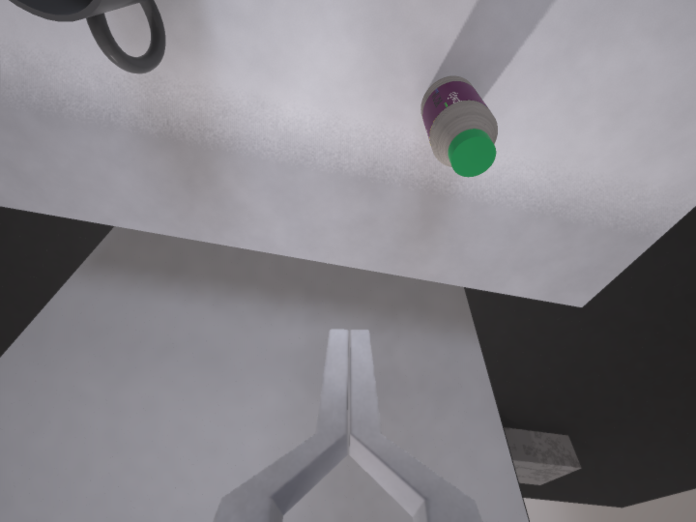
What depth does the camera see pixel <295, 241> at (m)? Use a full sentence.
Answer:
Along the camera's viewing axis, pixel <295, 241> is 0.427 meters out.
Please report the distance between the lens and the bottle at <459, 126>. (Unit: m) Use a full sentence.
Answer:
The bottle at <459, 126> is at a depth of 0.237 meters.
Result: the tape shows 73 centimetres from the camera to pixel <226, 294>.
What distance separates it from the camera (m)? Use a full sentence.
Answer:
In camera coordinates, pixel <226, 294> has a depth of 0.73 meters.
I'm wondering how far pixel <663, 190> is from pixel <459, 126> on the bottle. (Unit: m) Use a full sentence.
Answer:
The straight-line distance between pixel <459, 126> on the bottle and pixel <663, 190> is 0.285 meters.
